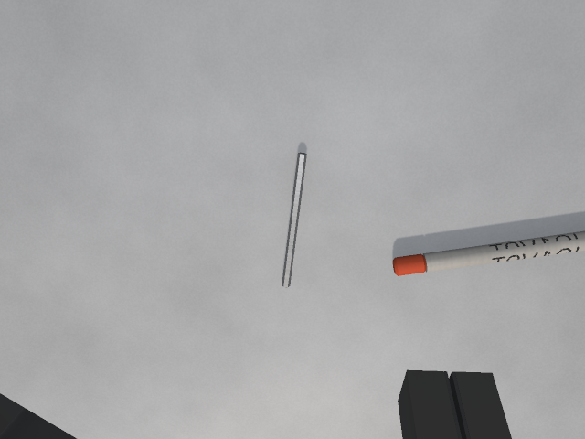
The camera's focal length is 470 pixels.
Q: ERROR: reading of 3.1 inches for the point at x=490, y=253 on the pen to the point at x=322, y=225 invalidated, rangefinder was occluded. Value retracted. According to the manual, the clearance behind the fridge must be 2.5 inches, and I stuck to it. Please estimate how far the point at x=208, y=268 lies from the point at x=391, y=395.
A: 3.9 inches
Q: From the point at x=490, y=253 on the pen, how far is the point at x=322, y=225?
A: 2.6 inches
